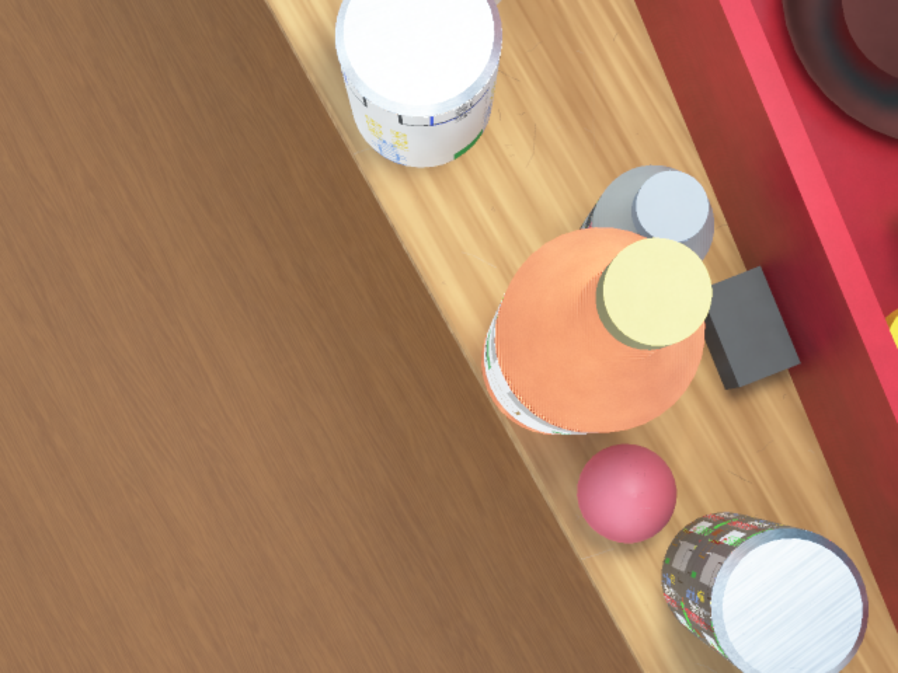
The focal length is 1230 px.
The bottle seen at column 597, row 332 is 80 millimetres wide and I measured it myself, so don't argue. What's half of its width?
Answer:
40 millimetres
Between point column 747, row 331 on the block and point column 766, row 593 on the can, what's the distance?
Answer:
About 158 millimetres
